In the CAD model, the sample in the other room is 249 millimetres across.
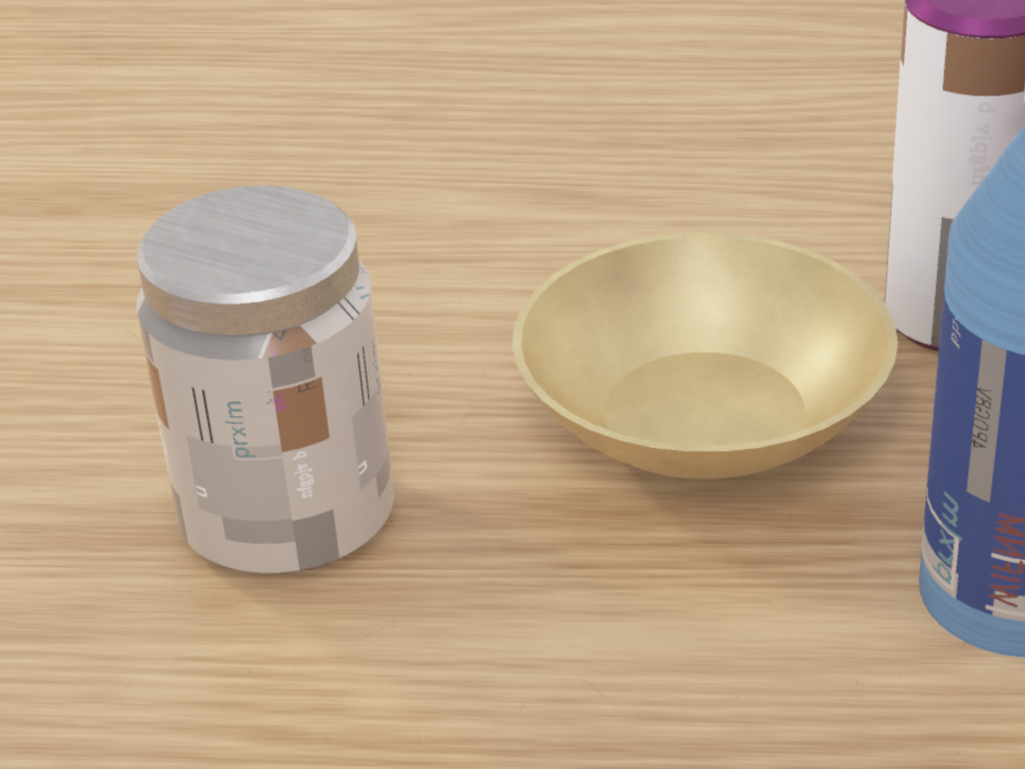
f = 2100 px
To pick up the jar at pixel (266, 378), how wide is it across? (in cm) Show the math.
Distance from the camera ~ 64.5 cm
Edges: (153, 394), (379, 365)
Span in pixels = sqrt((379 - 153)**2 + (394 - 365)**2) = 228 px
Actual span = distance from the camera * span in pixels / focal length = 64.5 * 228 / 2100 = 7.0 cm
